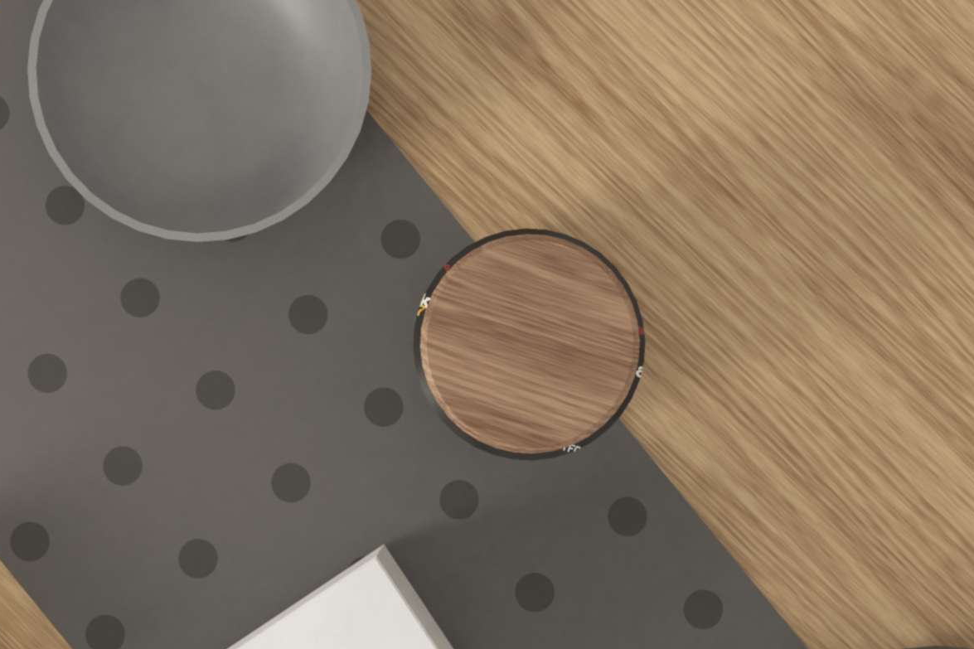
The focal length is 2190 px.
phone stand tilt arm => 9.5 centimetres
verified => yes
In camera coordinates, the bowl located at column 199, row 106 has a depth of 79.5 centimetres.
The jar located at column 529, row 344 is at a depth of 66.8 centimetres.
